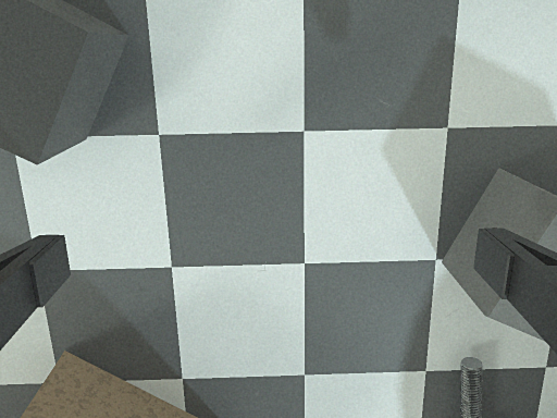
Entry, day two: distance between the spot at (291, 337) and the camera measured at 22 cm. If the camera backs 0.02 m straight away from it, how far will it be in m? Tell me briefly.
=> That would be 0.24 m.
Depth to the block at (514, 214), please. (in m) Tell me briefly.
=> The z-distance from the camera to the block at (514, 214) is 0.175 m.
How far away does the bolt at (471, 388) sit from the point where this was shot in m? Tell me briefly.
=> The distance between the lens and the bolt at (471, 388) is 0.216 m.
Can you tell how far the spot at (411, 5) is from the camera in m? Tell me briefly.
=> The spot at (411, 5) has a depth from the camera of 0.177 m.
